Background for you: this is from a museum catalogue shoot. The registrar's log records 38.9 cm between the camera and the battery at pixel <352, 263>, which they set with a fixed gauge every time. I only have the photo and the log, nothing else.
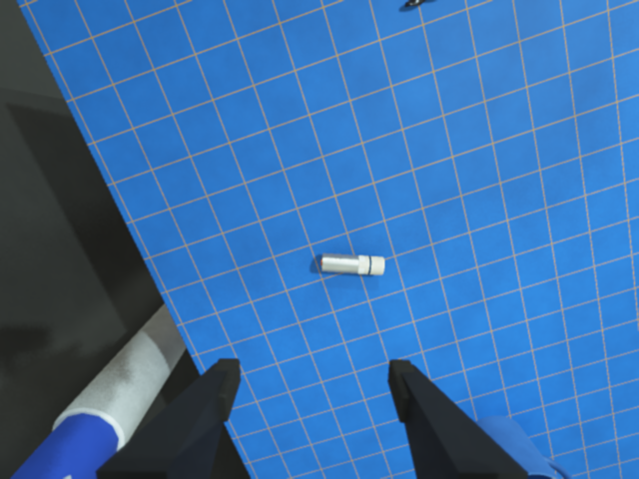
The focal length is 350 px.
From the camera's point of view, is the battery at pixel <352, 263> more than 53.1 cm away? no
